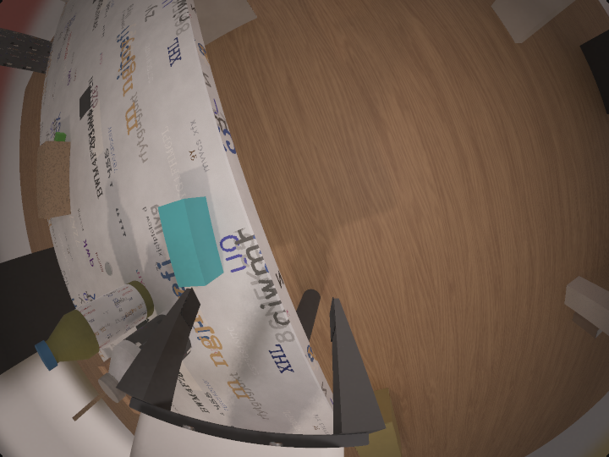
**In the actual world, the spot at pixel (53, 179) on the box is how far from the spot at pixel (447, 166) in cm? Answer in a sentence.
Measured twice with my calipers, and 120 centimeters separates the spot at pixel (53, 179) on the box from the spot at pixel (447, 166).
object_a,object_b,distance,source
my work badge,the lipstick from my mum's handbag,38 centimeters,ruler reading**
That's given as 120 centimeters.

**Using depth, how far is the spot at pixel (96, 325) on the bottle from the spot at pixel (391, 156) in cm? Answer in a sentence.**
I get 100.1 centimeters.

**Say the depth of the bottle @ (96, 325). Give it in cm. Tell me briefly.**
15.5 centimeters from the camera.

